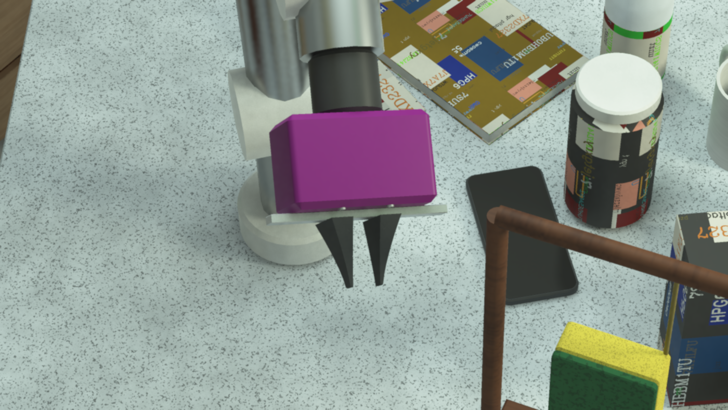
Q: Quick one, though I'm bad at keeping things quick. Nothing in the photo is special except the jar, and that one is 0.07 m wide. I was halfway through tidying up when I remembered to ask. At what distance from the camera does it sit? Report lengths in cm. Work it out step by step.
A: True size: about 7.0 cm (your figure)
Edges: (568, 137), (658, 144)
Size in pixels = sqrt((658 - 568)^2 + (144 - 137)^2) = 90 px
Focal length: about 1930 px
Depth = focal length * true size / size in pixels = 1930 * 7.0 / 90 = 150.1 cm
